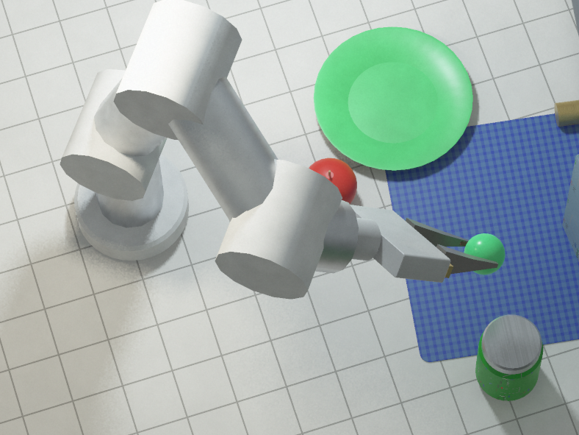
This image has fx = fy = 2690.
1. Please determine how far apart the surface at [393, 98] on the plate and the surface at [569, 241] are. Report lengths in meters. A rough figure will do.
0.3
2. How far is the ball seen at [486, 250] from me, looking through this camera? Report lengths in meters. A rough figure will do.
2.8
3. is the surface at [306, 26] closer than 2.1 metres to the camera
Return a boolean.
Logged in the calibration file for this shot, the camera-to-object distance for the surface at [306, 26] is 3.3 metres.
False
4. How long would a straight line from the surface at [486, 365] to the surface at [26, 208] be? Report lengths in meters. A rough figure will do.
0.6
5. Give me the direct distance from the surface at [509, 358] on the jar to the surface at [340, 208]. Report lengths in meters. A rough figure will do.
0.3
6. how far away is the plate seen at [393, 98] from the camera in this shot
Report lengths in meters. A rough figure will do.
3.3
